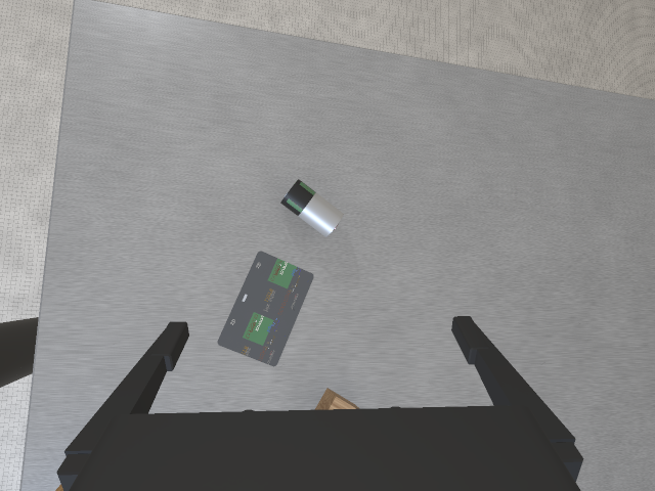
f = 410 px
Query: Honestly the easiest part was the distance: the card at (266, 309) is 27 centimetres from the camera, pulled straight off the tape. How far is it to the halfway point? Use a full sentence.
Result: It works out to 13.5 centimetres.
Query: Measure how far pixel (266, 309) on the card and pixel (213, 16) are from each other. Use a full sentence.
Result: The direct distance between pixel (266, 309) on the card and pixel (213, 16) works out to 84.1 centimetres.
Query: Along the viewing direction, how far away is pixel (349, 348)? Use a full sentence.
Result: Along the camera's viewing axis, pixel (349, 348) is 28.1 centimetres out.
